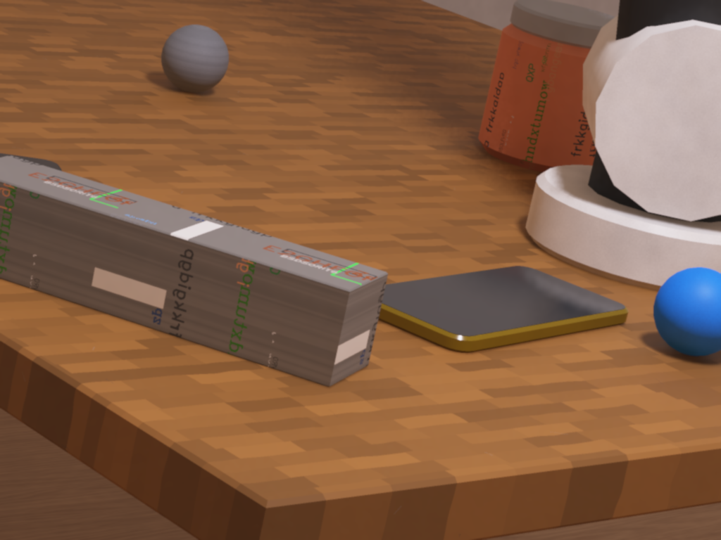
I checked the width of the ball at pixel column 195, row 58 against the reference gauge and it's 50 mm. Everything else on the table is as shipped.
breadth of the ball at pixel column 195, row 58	50 mm
